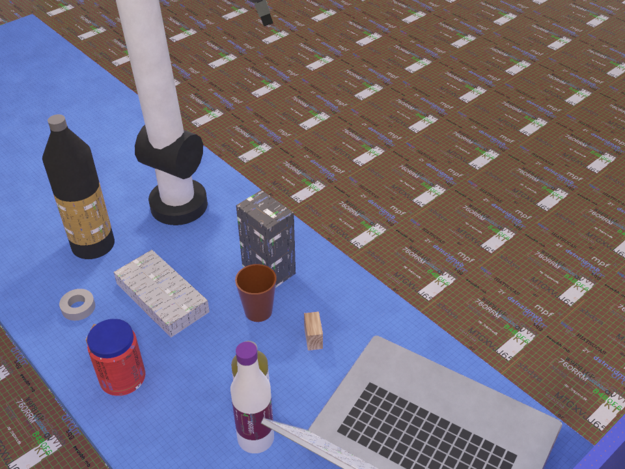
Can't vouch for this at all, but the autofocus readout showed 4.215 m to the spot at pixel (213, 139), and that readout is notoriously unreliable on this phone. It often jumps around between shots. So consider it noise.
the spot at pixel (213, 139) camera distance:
3.035 m
